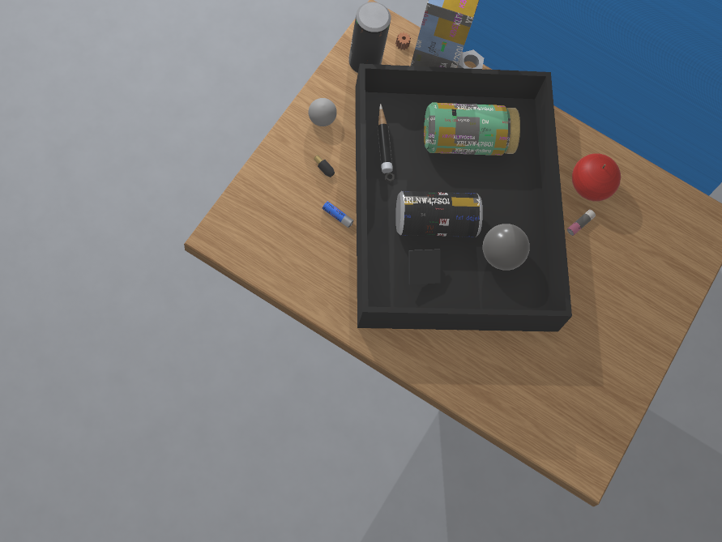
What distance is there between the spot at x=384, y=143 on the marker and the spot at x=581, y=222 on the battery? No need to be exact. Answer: Somewhere around 0.3 m.
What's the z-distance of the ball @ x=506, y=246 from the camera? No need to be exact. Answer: That's 1.6 m.
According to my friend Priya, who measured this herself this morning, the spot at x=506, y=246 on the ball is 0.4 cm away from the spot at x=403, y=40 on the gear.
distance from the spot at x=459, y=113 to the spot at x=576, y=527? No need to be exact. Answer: approx 1 m
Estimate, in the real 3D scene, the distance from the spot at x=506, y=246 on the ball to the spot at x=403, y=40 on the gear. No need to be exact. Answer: That 0.4 cm doesn't fit this picture. I'd estimate 0.4 m.
